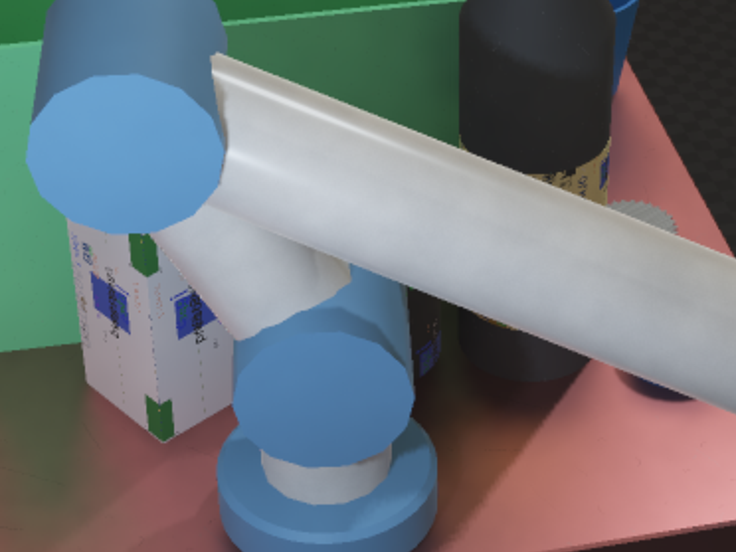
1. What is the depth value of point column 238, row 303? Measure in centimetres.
Its depth is about 119.7cm.
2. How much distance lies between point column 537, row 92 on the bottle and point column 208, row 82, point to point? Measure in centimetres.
My estimate is 23.5cm.
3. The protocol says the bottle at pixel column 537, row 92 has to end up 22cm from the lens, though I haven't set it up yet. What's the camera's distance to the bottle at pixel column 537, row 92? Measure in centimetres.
Estimated at 128.6cm.
